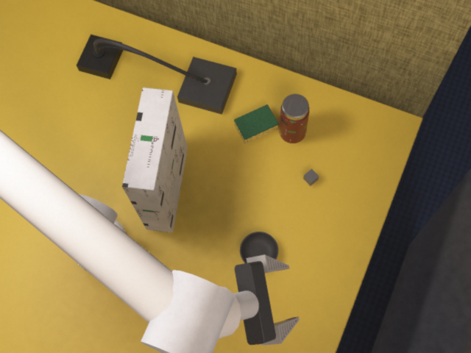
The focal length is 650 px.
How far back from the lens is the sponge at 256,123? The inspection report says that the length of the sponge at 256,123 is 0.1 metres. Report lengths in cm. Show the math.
True size = 10.0 cm, as given
Edges: (238, 132), (274, 115)
Size in pixels = √((274 - 238)² + (132 - 115)²) = 40 px
Depth = focal length × true size / size in pixels = 650 × 10.0 / 40 = 162.5 cm
